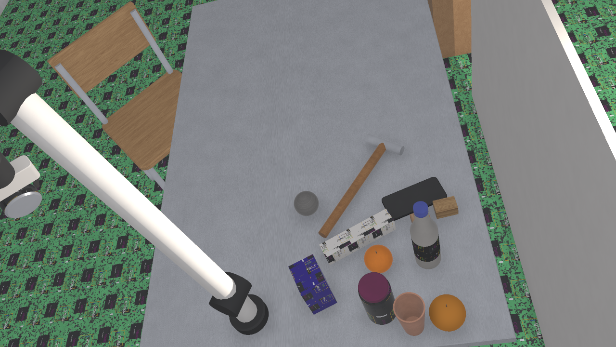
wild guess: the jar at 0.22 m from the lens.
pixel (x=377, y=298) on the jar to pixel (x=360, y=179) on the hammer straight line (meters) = 0.401
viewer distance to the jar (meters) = 1.095
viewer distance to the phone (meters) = 1.37
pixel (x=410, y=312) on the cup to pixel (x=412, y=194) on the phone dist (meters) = 0.317
